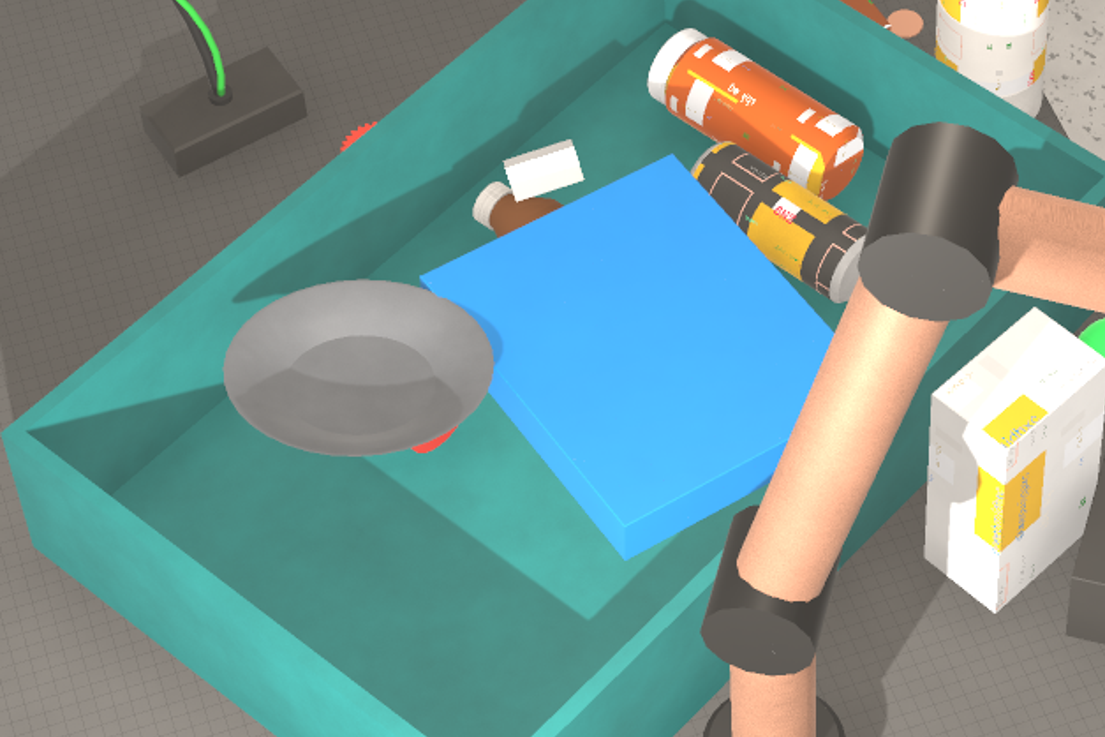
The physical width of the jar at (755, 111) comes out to 0.05 m.
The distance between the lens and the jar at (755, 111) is 2.4 m.
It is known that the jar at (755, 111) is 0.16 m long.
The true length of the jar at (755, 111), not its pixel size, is 0.16 m.
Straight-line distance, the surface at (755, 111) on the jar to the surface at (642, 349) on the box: 0.24 m.
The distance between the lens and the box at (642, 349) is 2.22 m.
